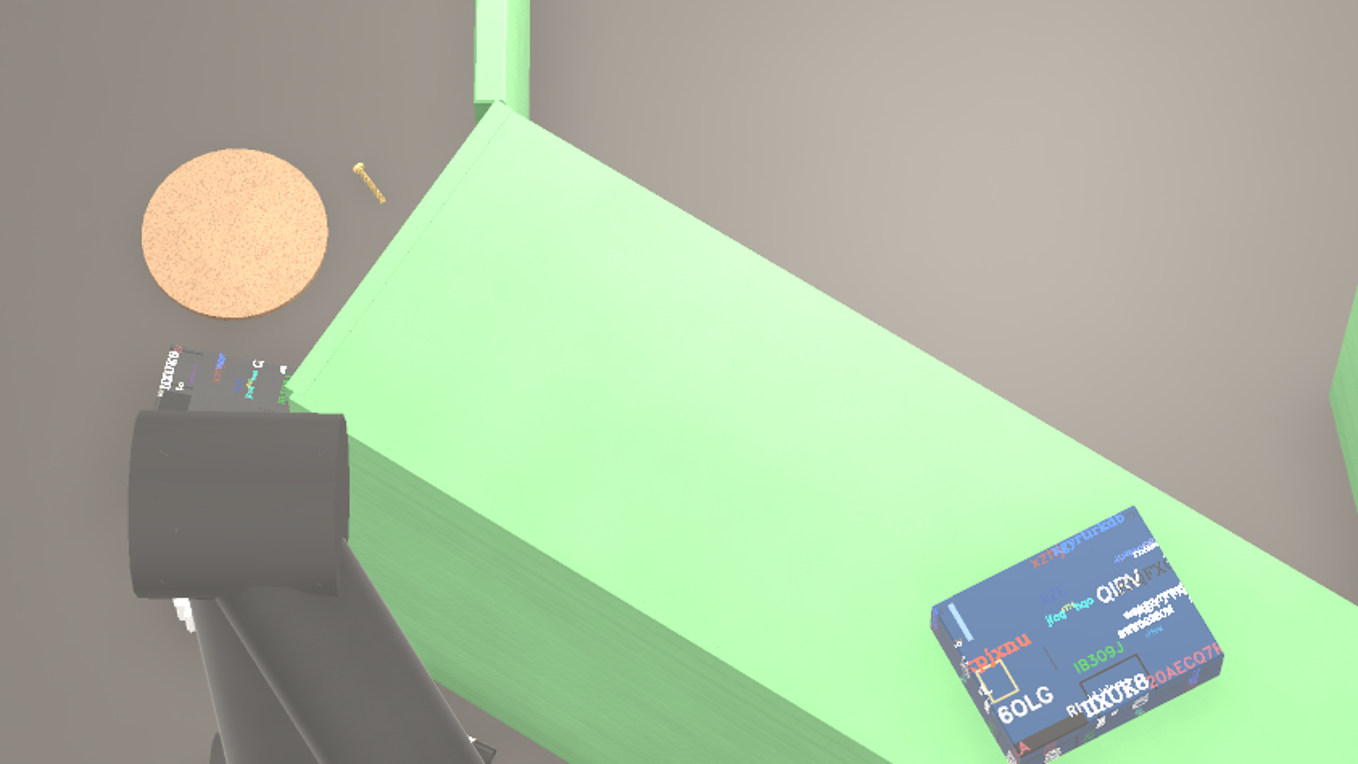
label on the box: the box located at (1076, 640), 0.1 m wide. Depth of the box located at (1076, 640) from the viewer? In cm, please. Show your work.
Actual size = 10.0 cm (from the question)
Edges: (969, 694), (1182, 586)
Apparent size = √((1182 − 969)² + (694 − 586)²) = 239 px
Focal length ≈ 5340 px
Distance from the camera = focal length × actual size ÷ apparent size = 5340 × 10.0 ÷ 239 = 223.4 cm
